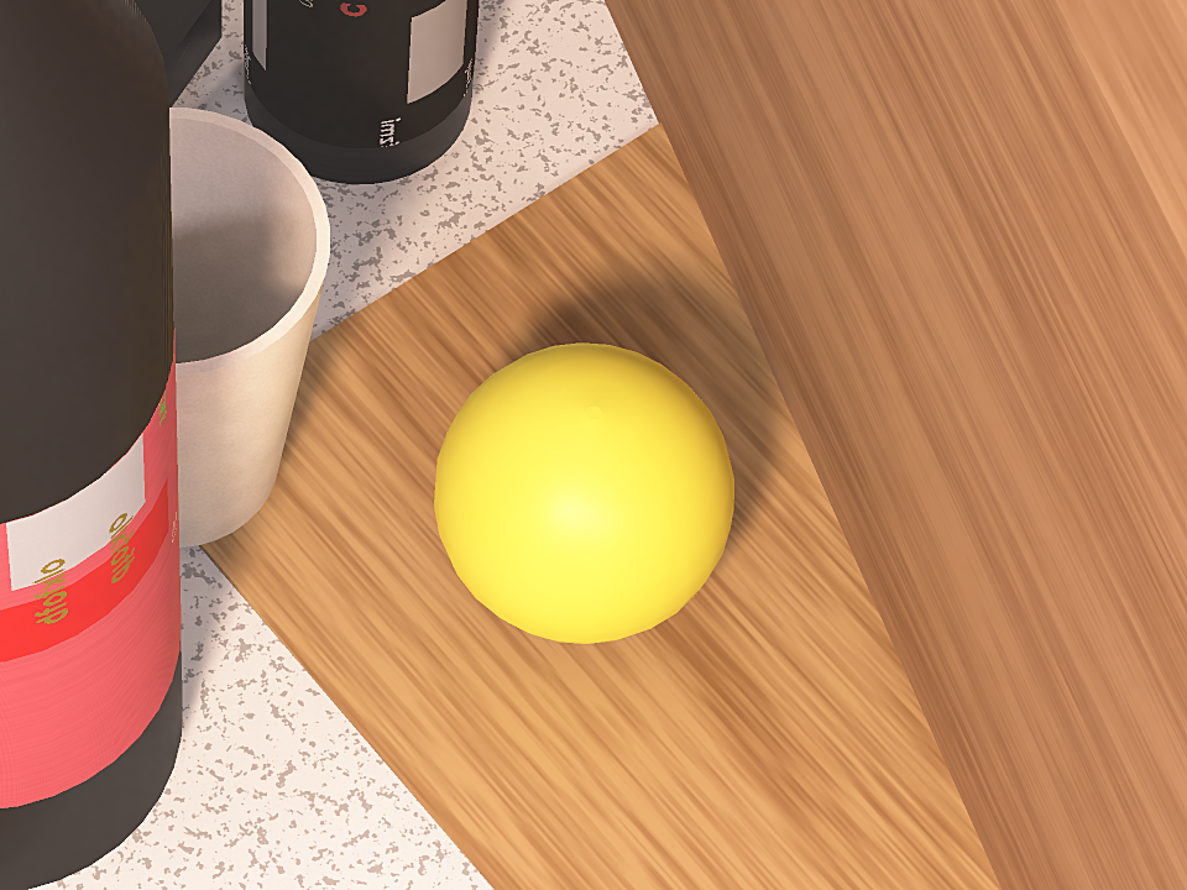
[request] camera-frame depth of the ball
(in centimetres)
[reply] 99 cm
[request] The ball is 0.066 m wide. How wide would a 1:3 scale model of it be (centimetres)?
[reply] 2.2 cm
